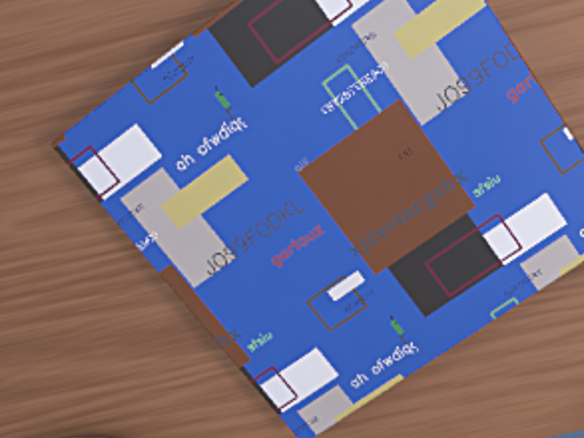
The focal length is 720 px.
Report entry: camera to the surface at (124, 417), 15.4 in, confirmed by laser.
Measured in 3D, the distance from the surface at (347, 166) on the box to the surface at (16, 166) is 6.3 in.
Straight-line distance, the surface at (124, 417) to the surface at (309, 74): 8.1 in.
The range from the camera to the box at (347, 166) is 12.5 in.
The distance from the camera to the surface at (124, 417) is 15.4 in.
